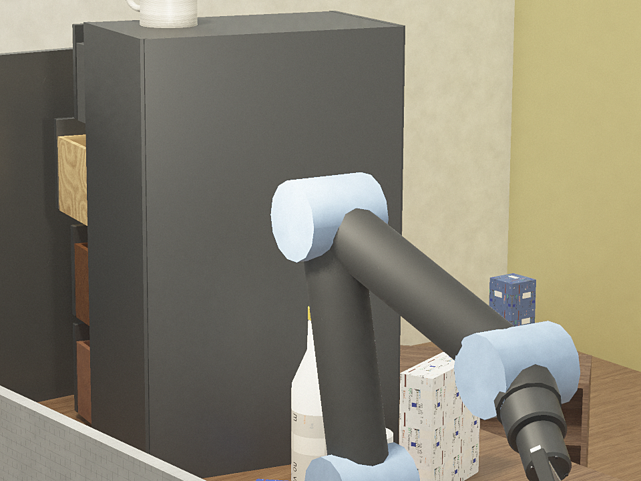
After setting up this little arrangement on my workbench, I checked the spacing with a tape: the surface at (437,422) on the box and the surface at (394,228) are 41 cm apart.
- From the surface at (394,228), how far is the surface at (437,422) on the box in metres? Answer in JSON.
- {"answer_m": 0.41}
